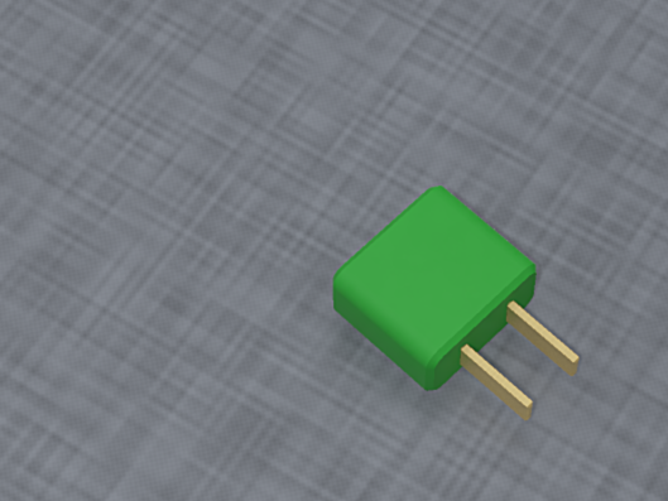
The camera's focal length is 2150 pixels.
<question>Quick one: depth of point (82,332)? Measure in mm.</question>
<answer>415 millimeters or so.</answer>
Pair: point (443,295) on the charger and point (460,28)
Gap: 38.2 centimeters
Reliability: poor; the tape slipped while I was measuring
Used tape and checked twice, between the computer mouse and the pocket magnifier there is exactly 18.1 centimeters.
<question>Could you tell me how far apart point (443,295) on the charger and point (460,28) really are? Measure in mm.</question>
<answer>approx 72 millimeters</answer>
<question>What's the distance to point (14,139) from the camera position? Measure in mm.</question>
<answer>Estimated at 436 millimeters.</answer>
